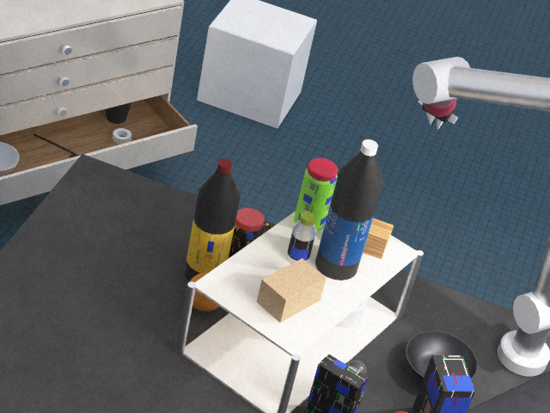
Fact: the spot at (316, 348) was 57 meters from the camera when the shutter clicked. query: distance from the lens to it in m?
It looks closer to 2.6 meters, so I'd double-check that 57 meters.
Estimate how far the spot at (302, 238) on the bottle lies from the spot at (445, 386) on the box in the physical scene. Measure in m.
0.4 meters.
